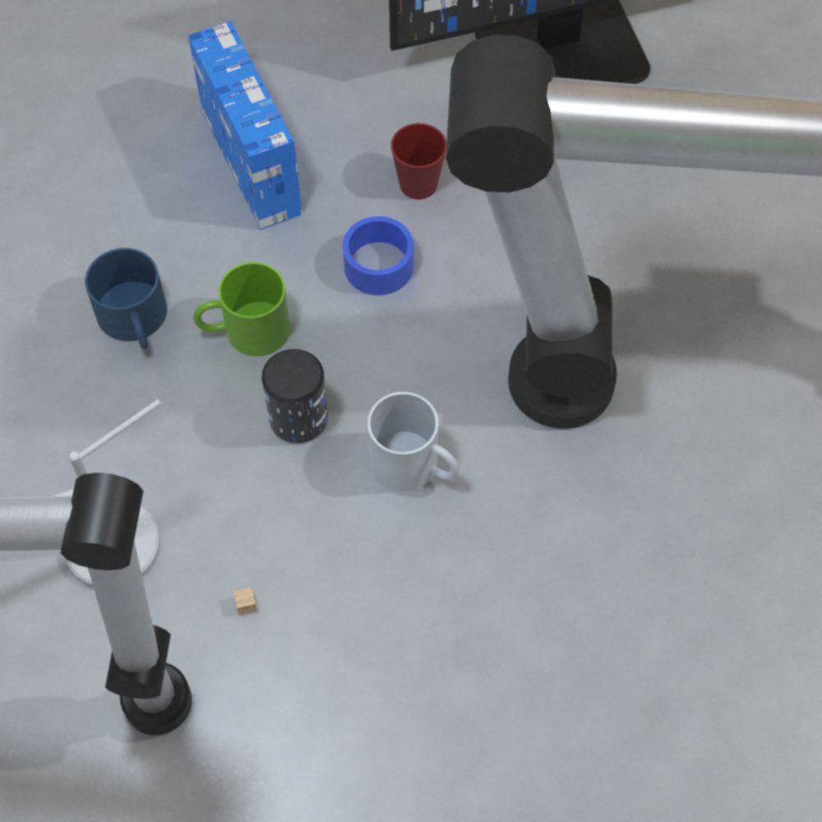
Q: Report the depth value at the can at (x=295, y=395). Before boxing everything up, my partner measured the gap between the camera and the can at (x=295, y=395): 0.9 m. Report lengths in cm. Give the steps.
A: Distance = 90.0 cm (your figure)
There's nothing to calculate: the depth is 90.0 cm.
